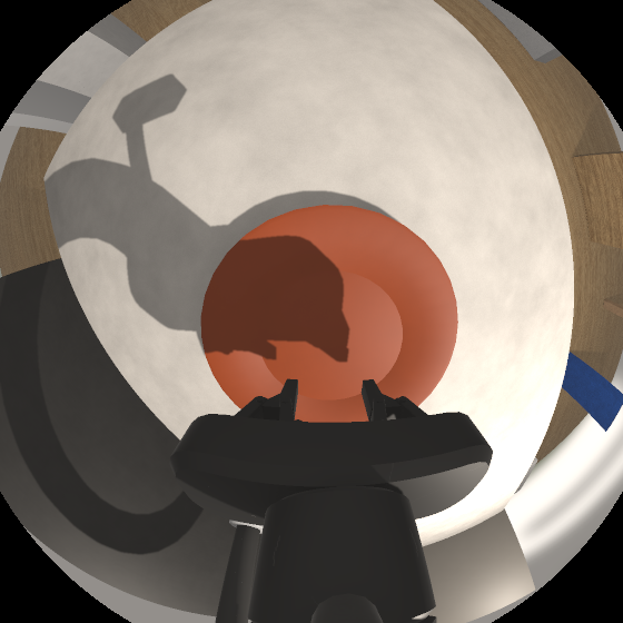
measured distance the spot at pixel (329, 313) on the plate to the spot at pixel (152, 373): 19 centimeters
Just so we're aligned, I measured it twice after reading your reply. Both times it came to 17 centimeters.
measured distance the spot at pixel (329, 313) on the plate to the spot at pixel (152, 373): 17 centimeters
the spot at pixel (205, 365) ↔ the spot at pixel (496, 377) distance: 26 centimeters
